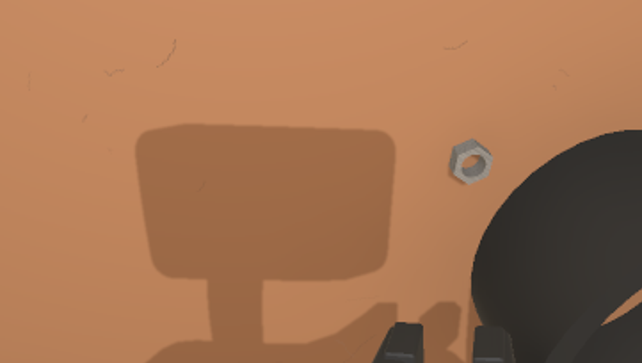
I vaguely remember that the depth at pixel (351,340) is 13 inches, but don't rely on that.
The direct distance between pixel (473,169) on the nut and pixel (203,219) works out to 3 inches.
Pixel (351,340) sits 7 inches from the camera.
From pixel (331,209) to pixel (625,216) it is 3 inches.
